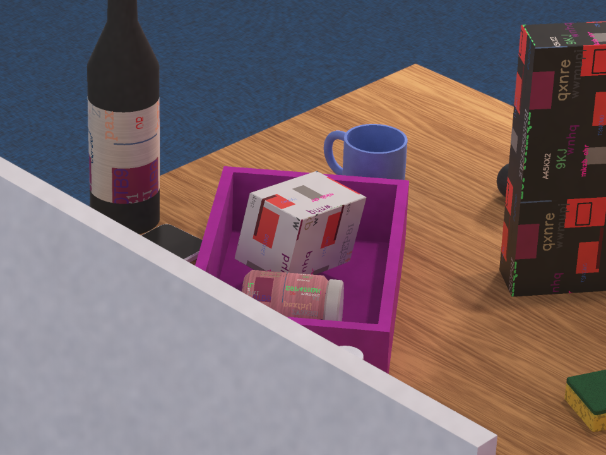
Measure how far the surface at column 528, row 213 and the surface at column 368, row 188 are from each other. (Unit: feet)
0.6 ft.
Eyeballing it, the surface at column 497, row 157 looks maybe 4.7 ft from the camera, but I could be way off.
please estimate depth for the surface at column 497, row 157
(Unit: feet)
8.2 ft.
